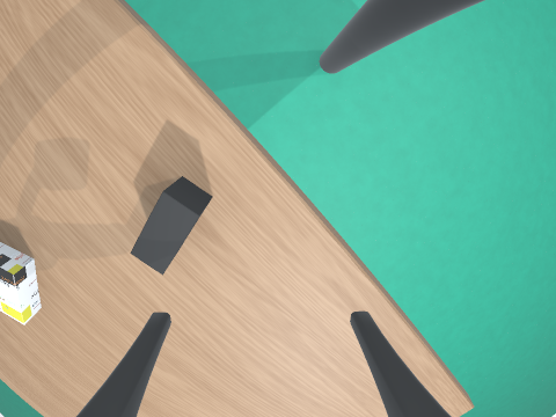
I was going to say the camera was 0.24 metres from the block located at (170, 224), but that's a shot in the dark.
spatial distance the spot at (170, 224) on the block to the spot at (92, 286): 0.14 metres
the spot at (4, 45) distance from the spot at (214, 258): 0.273 metres
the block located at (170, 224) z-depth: 0.179 metres
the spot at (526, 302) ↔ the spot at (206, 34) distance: 2.182 metres
